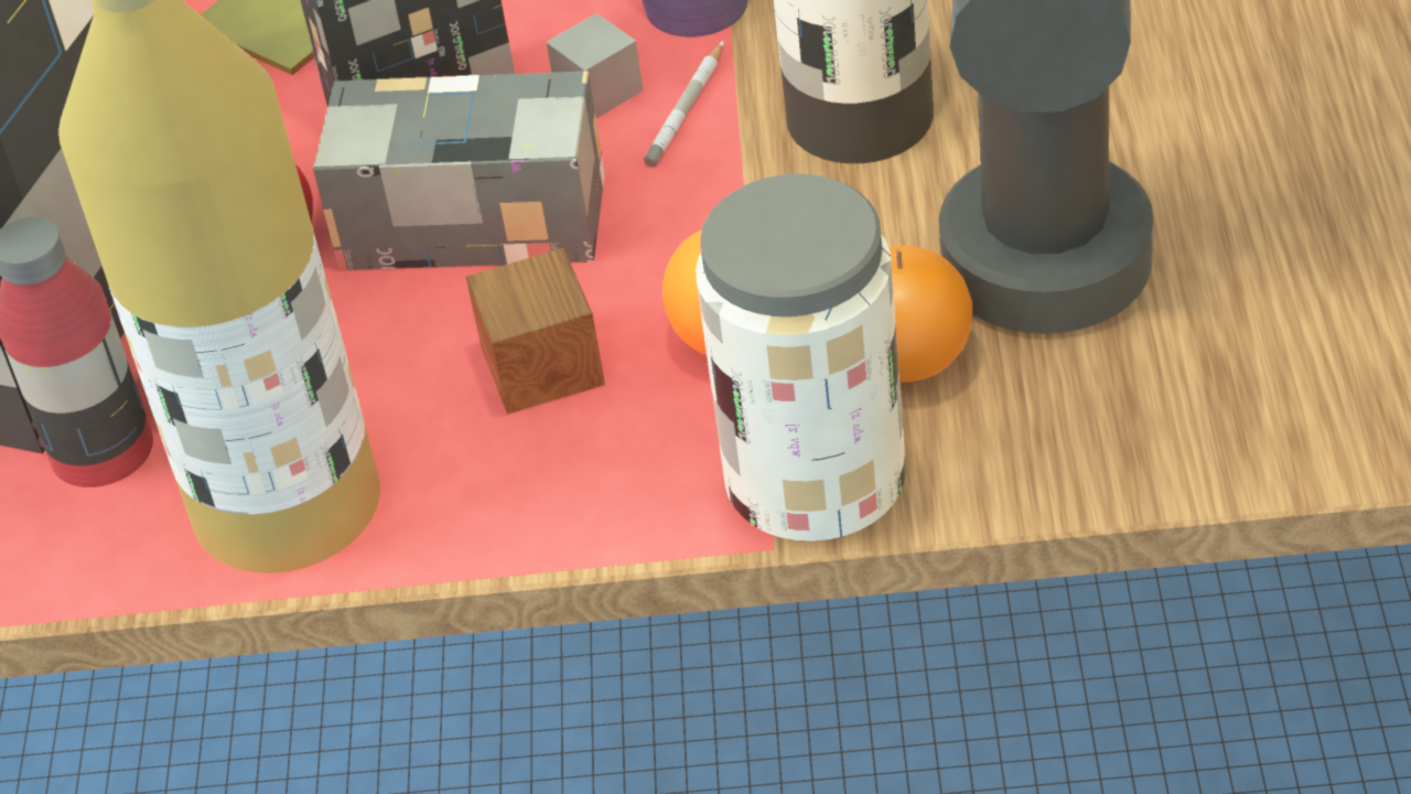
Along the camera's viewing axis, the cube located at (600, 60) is 144 cm out.
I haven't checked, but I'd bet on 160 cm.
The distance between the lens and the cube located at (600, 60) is 144 cm.
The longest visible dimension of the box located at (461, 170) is 14 cm.
